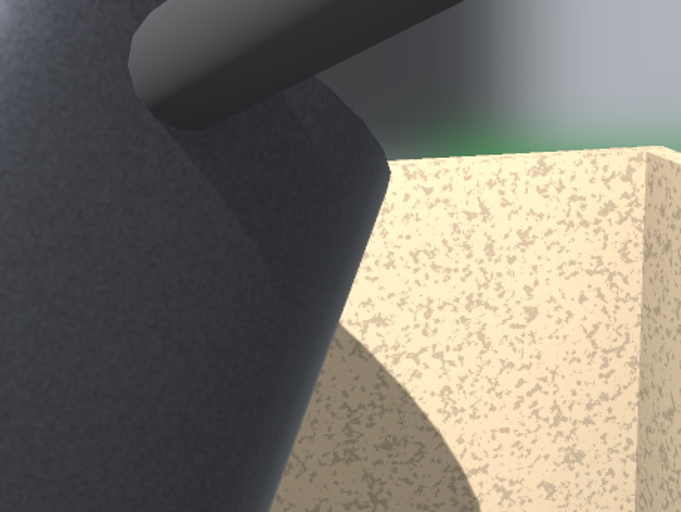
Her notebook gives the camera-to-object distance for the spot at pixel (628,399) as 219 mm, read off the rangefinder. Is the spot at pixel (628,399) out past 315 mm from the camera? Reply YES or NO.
NO
